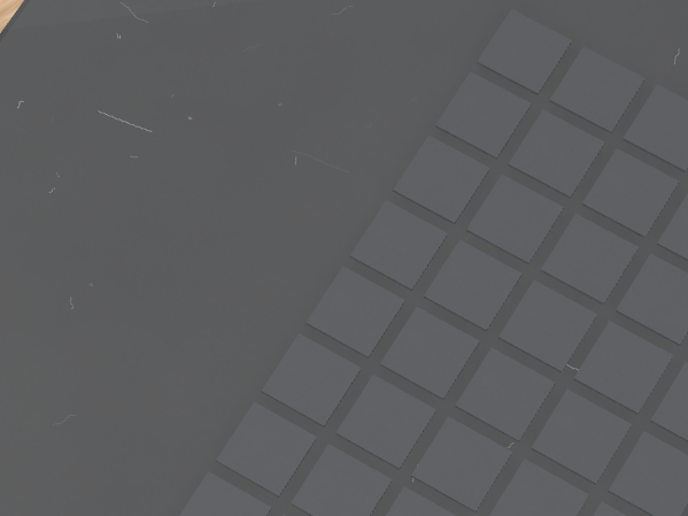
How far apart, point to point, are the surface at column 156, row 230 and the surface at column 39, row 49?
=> 0.054 m
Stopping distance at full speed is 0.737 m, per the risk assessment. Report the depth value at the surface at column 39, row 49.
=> 0.725 m
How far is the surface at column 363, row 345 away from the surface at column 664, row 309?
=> 0.067 m
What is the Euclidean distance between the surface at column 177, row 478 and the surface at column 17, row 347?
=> 0.047 m
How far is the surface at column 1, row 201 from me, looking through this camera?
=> 0.708 m
